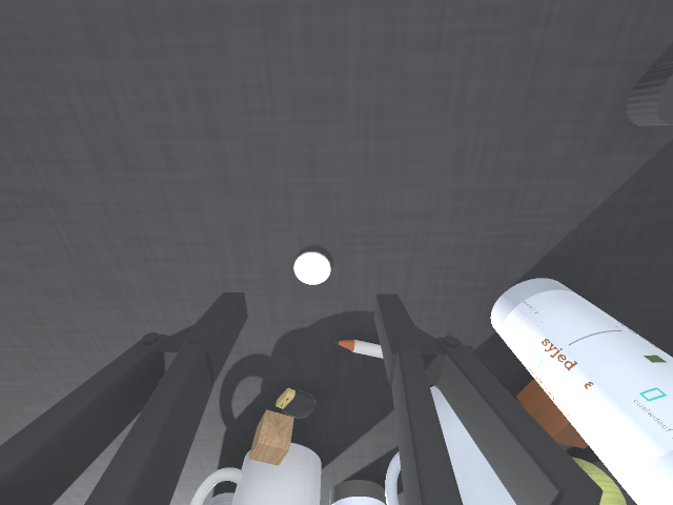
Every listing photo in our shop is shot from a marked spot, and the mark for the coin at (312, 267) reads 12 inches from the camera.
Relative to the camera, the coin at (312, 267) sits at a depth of 12 inches.
